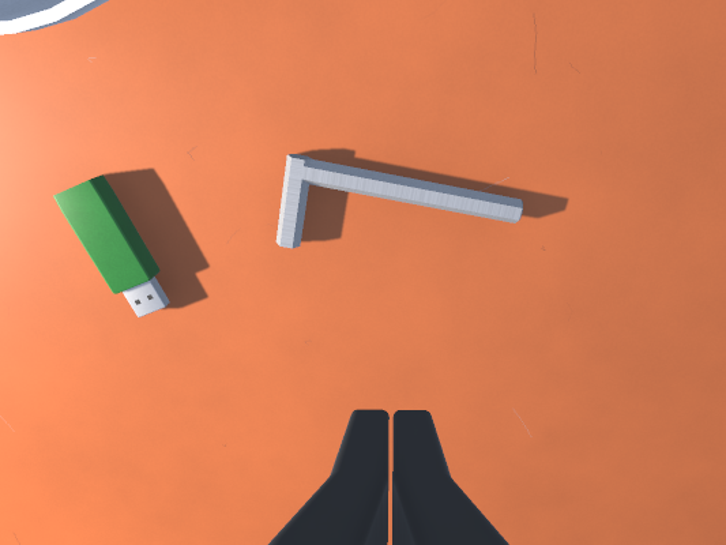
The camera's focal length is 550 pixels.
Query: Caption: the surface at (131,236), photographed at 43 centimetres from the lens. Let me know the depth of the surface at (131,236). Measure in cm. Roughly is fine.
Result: 43 centimetres
